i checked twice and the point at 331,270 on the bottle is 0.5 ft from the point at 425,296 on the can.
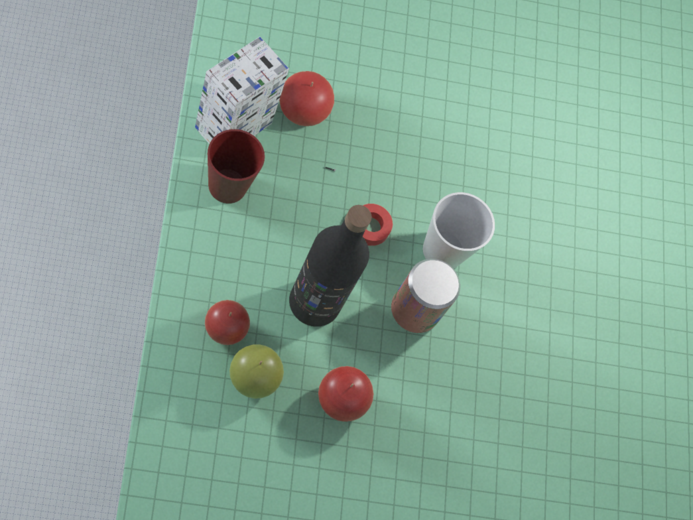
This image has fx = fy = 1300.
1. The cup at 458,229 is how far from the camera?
The depth is 5.7 ft.
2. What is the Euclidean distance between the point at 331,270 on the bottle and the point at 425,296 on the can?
It comes to 0.5 ft.
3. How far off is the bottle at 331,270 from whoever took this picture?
4.9 ft.
